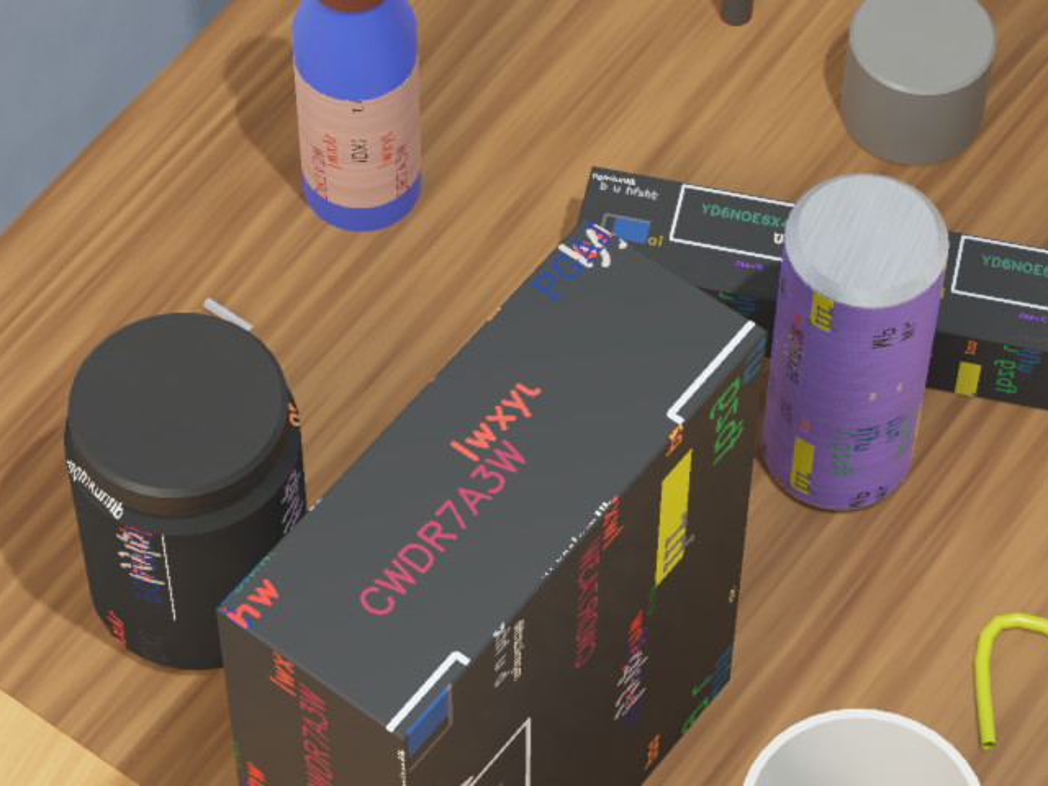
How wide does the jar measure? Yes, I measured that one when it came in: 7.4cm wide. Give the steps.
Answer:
Real size = 7.4 cm, as given
No estimate is needed, so the answer is 7.4 cm.
